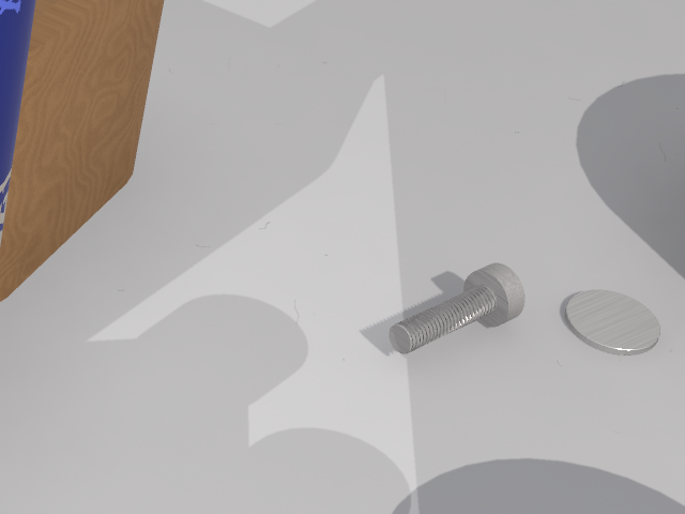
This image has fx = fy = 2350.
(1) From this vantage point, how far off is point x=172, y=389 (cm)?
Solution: approximately 56cm
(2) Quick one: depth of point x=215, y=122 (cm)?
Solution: approximately 65cm
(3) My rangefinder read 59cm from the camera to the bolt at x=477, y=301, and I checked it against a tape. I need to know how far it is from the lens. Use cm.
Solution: 59cm
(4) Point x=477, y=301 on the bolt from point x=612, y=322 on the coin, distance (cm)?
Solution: approximately 4cm
